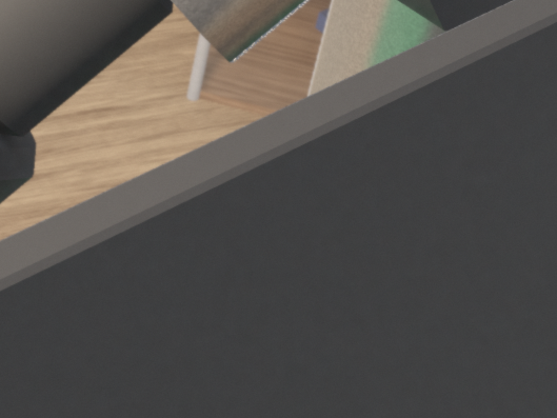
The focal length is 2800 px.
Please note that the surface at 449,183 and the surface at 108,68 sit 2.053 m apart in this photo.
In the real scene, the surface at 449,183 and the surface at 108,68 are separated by 2.053 m, point to point.
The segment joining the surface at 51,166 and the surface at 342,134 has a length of 1.966 m.
